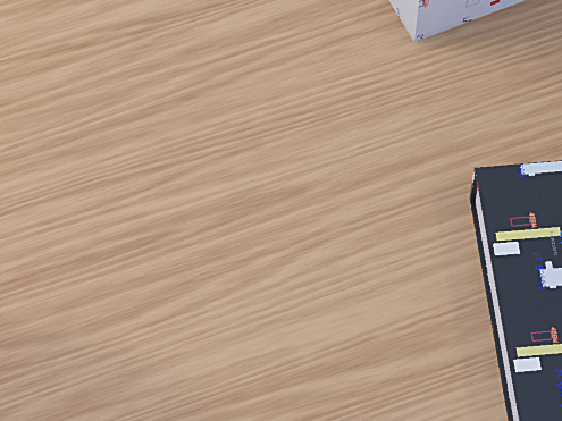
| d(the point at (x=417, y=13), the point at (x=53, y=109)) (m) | 0.153 |
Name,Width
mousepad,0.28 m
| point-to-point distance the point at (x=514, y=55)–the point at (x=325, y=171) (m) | 0.098 |
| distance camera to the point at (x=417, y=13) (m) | 1.056 |
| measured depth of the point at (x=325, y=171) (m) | 1.04 |
